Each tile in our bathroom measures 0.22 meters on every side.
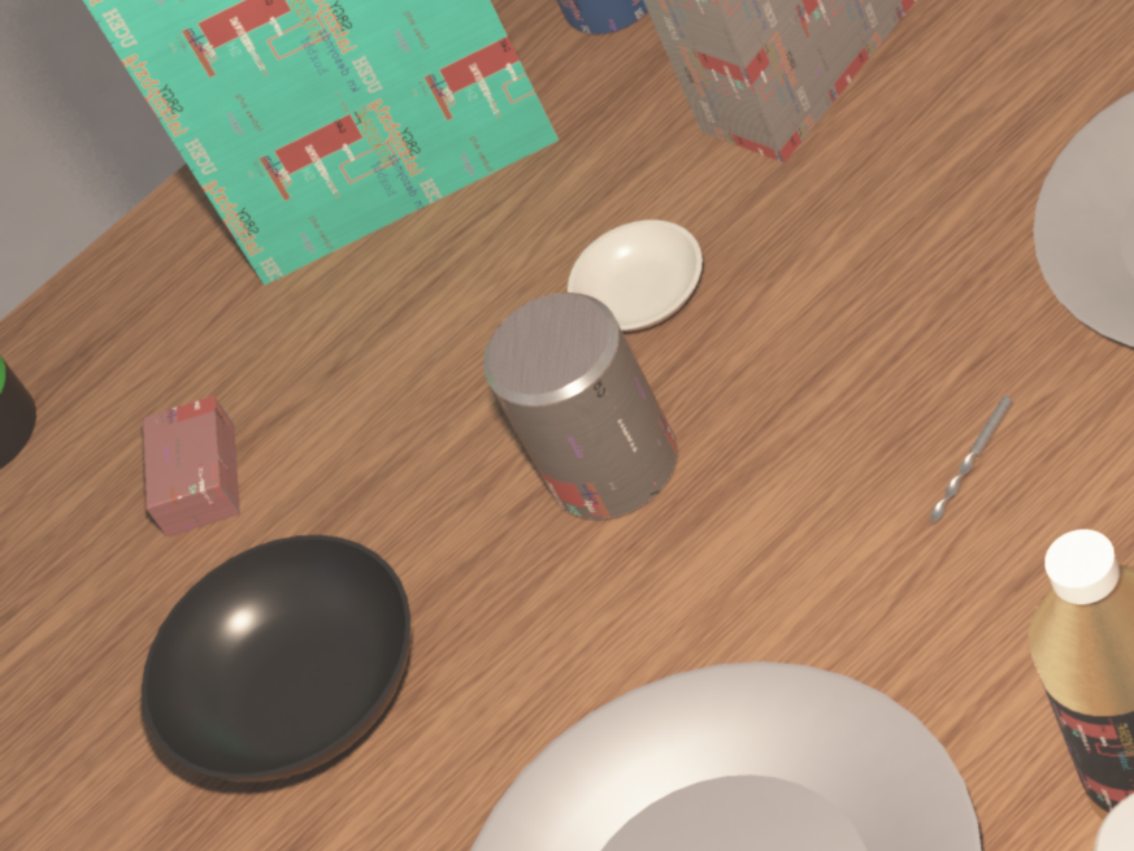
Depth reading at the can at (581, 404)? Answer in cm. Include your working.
True size ≈ 12.5 cm
Endpoints: (527, 303), (632, 509)
Size in pixels = √((632 - 527)² + (509 - 303)²) = 231 px
Focal length ≈ 3120 px
Distance = focal length · true size / size in pixels = 3120 · 12.5 / 231 = 168.8 cm
